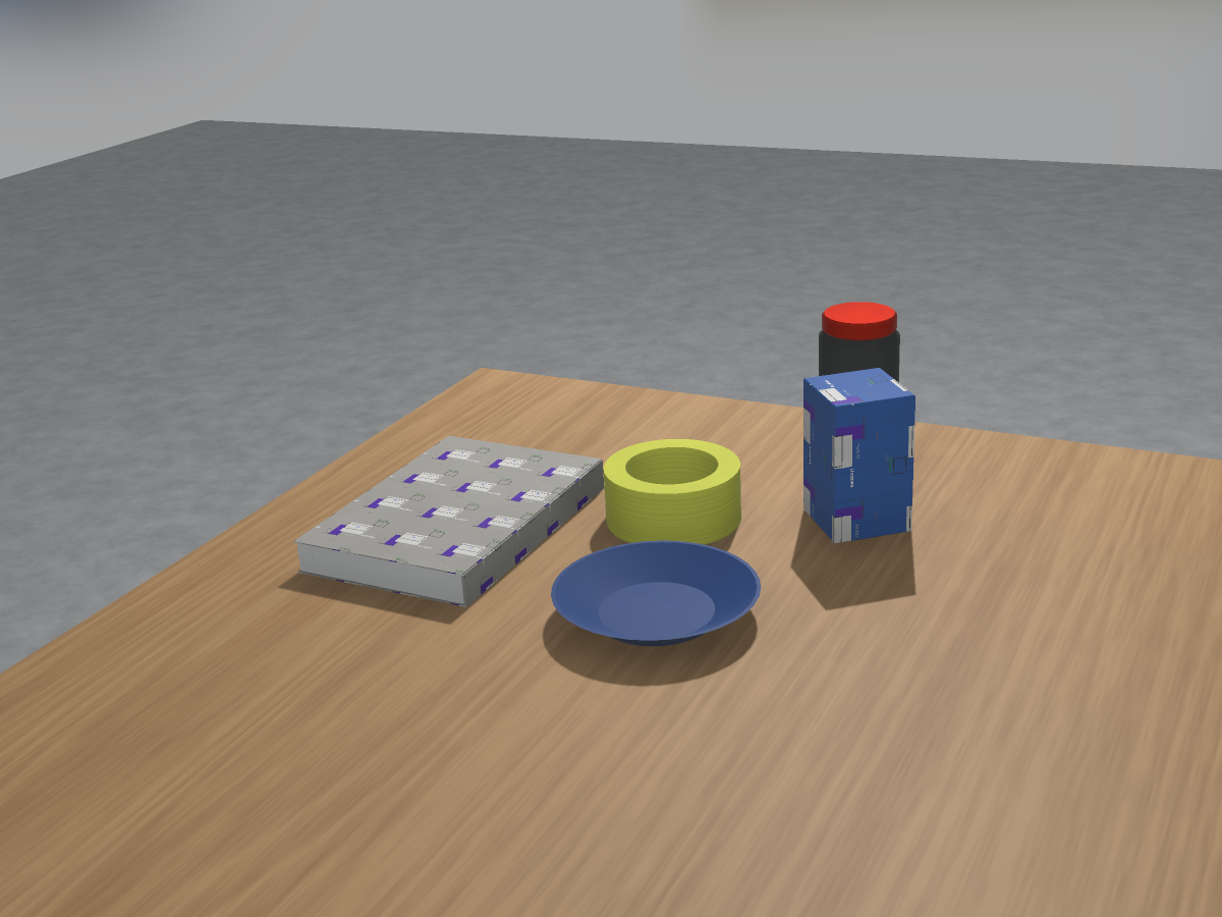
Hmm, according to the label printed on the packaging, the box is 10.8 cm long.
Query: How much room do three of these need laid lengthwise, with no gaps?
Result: 32.4 cm
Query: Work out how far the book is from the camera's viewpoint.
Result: approximately 98.5 cm
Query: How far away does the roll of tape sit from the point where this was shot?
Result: approximately 96.8 cm
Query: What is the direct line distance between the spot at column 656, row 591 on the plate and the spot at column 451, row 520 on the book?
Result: approximately 15 cm
